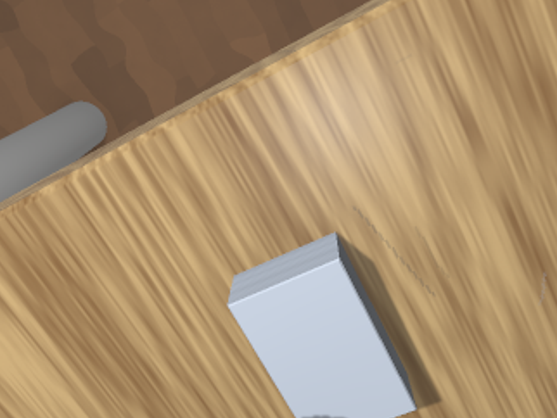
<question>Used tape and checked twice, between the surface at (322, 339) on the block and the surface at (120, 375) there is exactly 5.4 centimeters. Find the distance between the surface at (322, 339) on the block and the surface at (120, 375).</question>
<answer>5.4 centimeters</answer>
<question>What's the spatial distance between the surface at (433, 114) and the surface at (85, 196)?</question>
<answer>7.4 centimeters</answer>
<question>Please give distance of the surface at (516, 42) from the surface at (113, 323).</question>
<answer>10.5 centimeters</answer>
